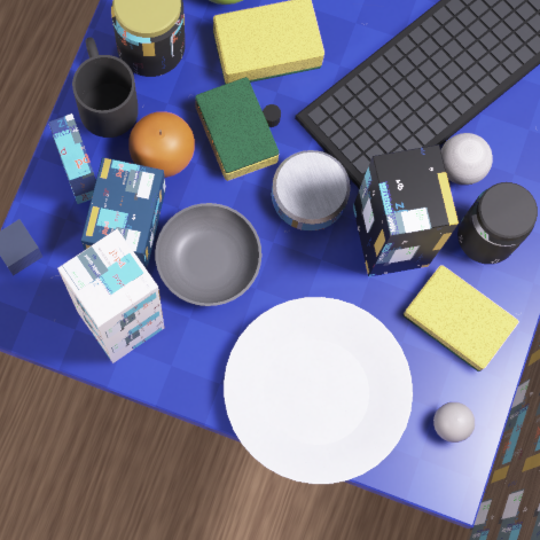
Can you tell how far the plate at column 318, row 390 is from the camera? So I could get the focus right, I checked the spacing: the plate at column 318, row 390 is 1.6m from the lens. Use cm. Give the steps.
Depth ≈ 160.0 cm (as stated)
Answer: 160.0 cm
